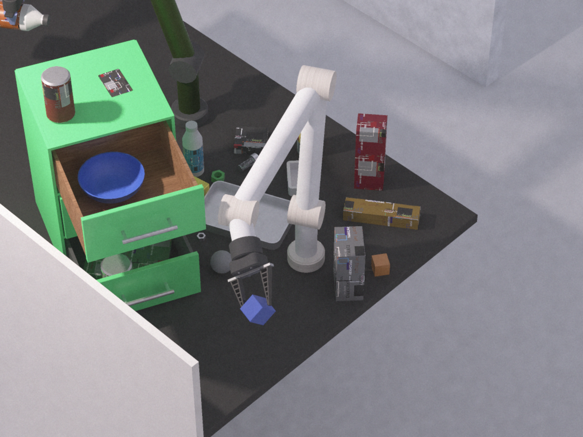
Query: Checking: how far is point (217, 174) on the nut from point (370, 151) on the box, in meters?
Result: 0.41 m
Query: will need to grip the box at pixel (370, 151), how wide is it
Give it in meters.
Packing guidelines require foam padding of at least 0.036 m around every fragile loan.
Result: 0.08 m
